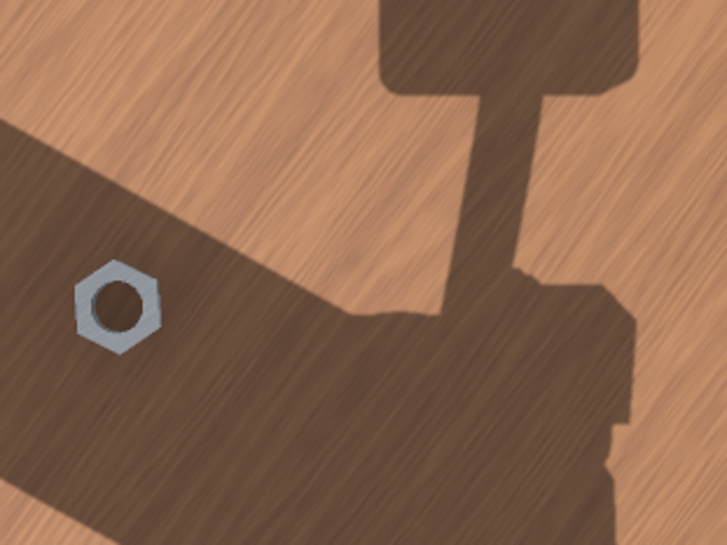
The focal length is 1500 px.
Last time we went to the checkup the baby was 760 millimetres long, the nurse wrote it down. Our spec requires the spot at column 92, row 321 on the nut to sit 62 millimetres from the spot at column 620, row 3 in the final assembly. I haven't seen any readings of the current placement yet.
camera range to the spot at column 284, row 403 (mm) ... 477
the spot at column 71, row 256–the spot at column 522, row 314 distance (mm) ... 144
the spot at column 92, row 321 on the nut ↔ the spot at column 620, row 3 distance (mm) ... 195
